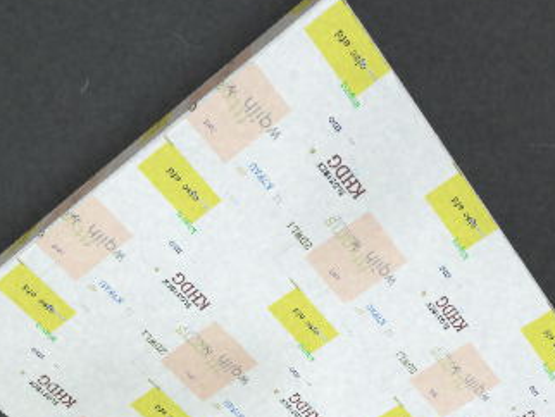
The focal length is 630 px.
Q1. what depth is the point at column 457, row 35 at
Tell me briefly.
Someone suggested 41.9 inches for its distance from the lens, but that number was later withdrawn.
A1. I'd estimate 7.3 inches.

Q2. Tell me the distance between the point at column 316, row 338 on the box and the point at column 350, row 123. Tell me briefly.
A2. Estimated: 2.5 inches.

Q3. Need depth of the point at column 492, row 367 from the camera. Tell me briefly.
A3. That's 7.6 inches.

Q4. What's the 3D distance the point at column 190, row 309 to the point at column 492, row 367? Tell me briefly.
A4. Approximately 3.7 inches.

